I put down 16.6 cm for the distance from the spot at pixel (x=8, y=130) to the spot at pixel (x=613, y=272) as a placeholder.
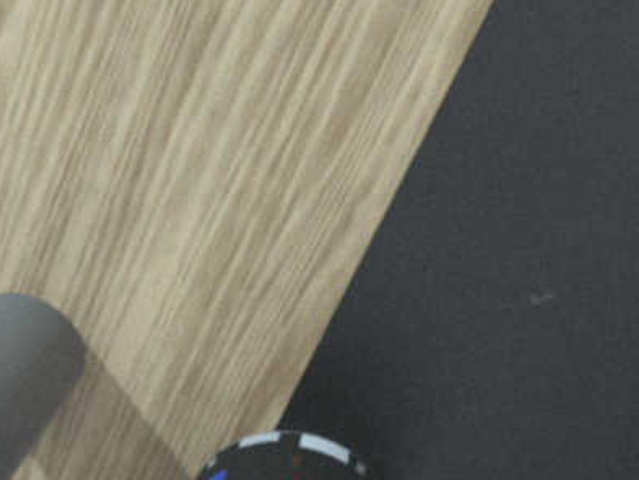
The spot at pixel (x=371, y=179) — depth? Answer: Roughly 29.1 cm
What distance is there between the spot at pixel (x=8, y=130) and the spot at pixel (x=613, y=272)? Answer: Roughly 19.7 cm
